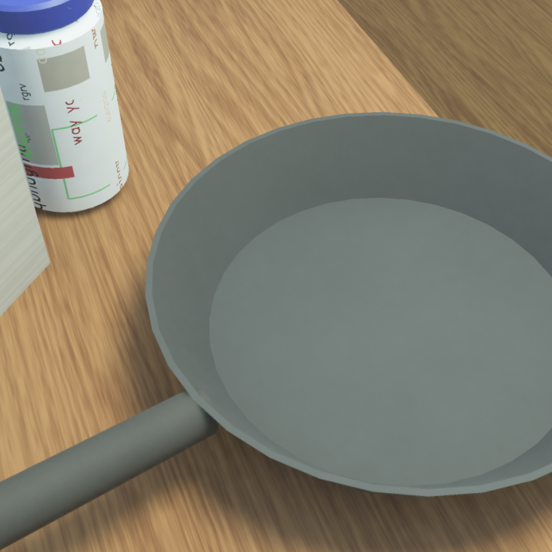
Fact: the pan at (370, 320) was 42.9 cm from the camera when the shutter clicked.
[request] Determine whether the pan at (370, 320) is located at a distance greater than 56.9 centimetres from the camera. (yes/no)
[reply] no
